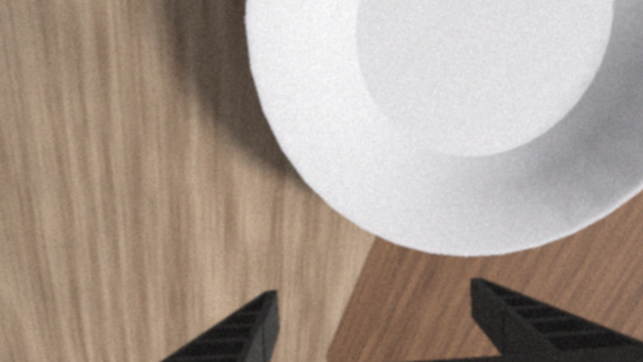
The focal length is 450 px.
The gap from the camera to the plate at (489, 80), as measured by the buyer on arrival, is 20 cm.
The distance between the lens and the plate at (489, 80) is 20 cm.
